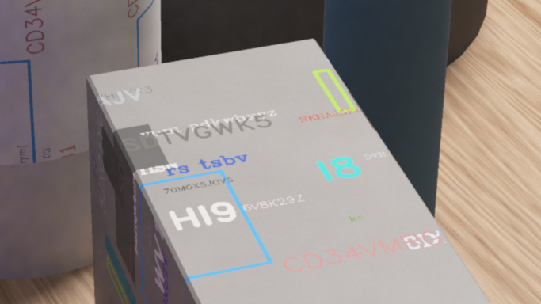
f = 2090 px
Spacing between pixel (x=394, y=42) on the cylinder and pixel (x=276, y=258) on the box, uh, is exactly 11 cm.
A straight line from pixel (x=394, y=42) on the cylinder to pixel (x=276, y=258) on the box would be 11 cm long.
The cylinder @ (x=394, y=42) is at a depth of 57 cm.
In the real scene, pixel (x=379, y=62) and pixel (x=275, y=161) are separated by 7 cm, point to point.
